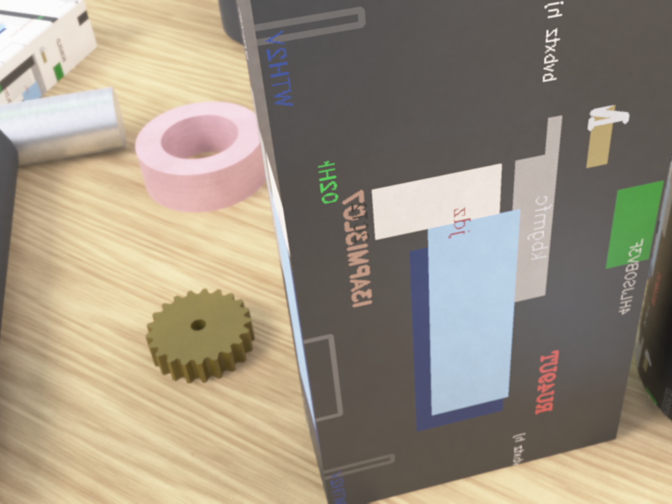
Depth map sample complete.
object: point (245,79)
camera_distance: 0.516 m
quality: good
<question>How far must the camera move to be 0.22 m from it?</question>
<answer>0.296 m</answer>
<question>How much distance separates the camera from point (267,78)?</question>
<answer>Around 0.195 m</answer>
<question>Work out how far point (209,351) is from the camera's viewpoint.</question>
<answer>Around 0.349 m</answer>
